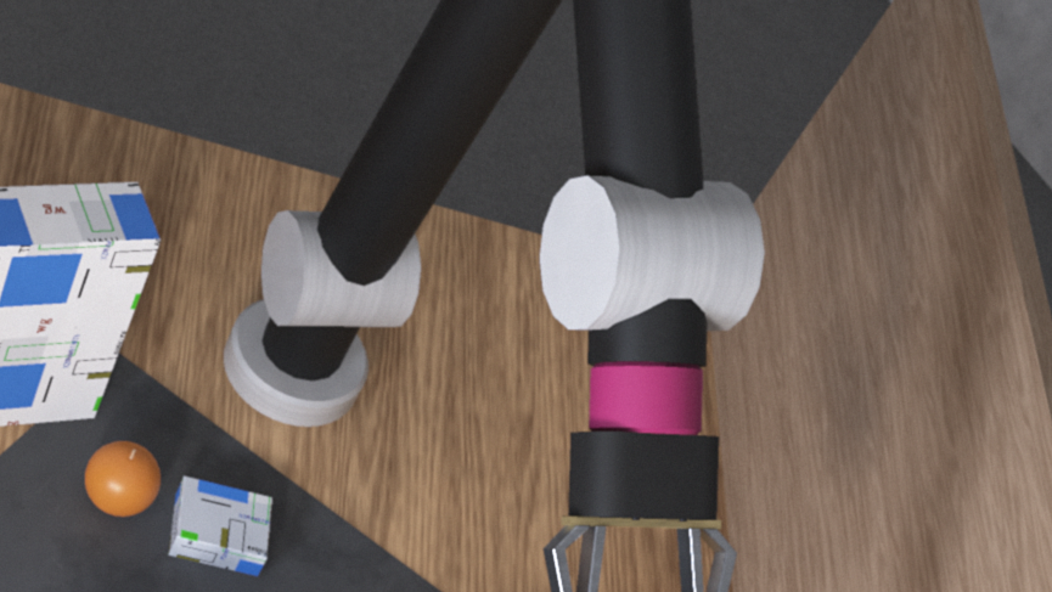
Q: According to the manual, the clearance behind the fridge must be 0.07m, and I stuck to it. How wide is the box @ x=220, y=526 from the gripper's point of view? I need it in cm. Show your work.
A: Distance ≈ 165.9 cm
Opposite edges: (175, 515), (268, 537)
Size in pixels = sqrt((268 - 175)^2 + (537 - 515)^2) = 96 px
Focal length ≈ 2030 px
Real size = distance * size in pixels / focal length = 165.9 * 96 / 2030 = 7.8 cm
